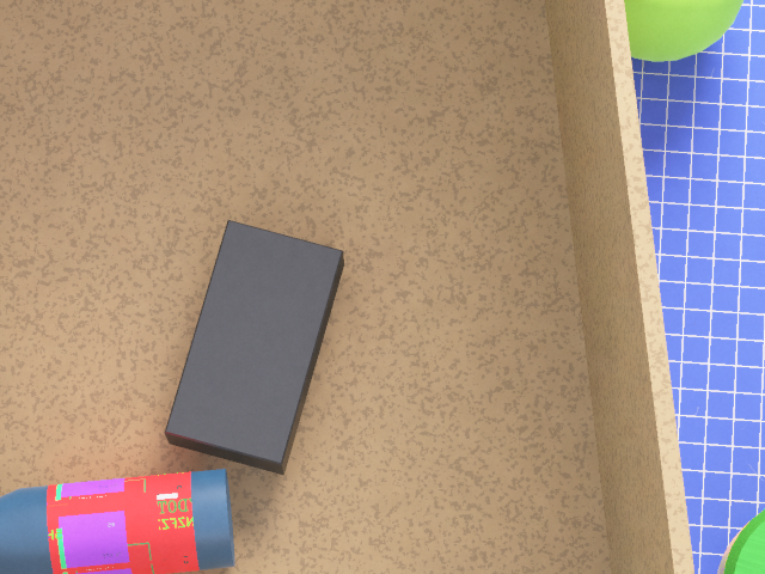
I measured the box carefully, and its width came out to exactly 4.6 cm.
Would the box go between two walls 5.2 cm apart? Yep
